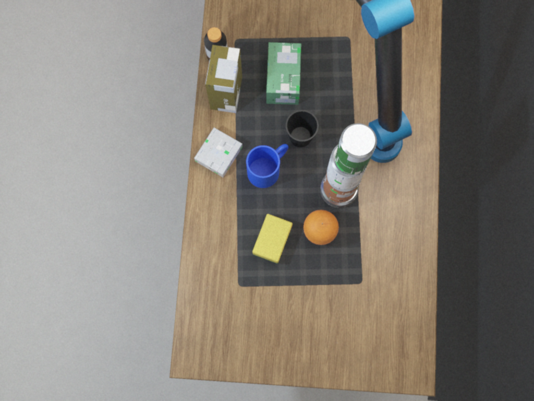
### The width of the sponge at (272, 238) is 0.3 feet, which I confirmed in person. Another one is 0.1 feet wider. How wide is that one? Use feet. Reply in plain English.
Going by the figure you gave, it's 0.4 feet.

